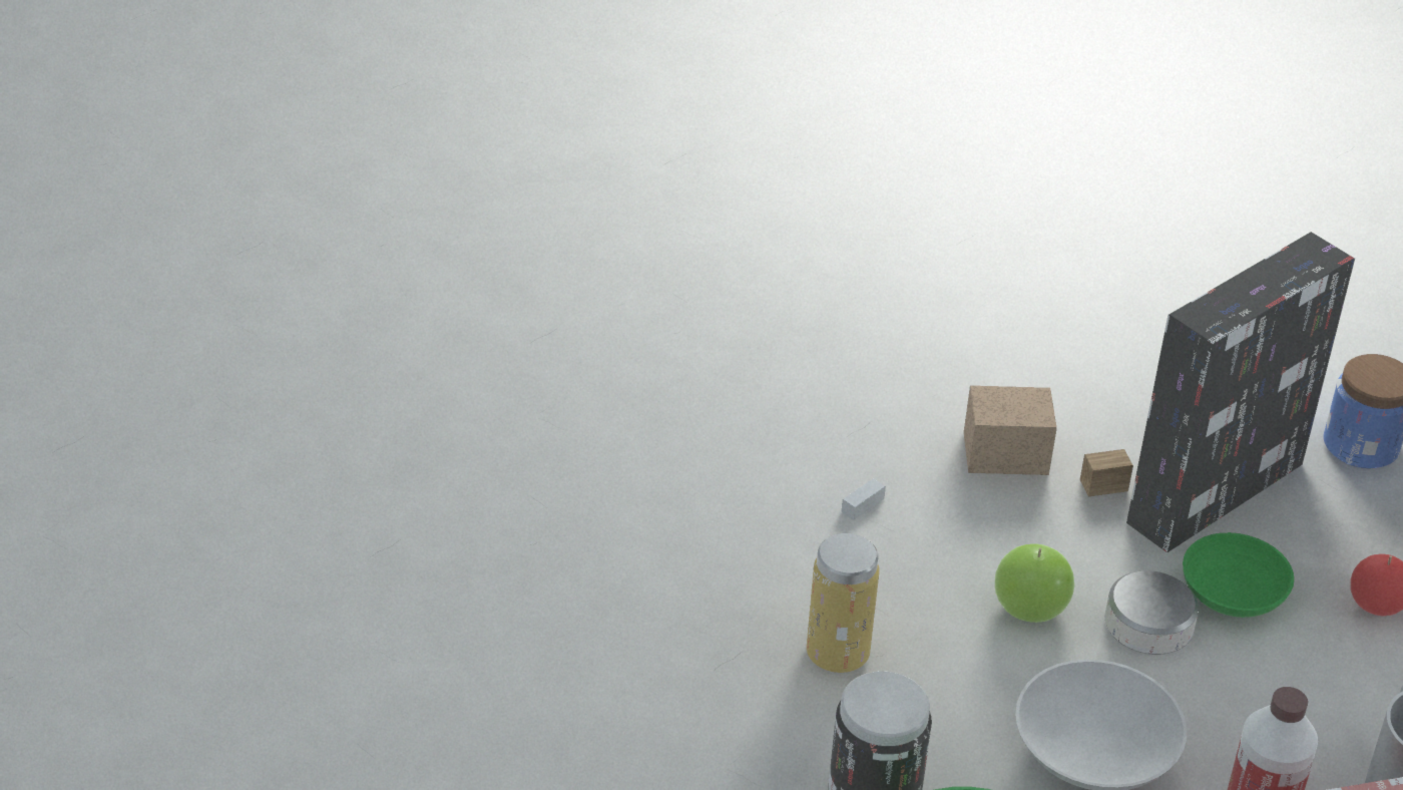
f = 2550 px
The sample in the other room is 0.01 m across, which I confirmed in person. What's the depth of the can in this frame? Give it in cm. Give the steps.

True size ~ 8.3 cm
Edges: (1107, 602), (1194, 622)
Size in pixels = sqrt((1194 - 1107)**2 + (622 - 602)**2) = 89 px
Depth = focal length * true size / size in pixels = 2550 * 8.3 / 89 = 237.8 cm
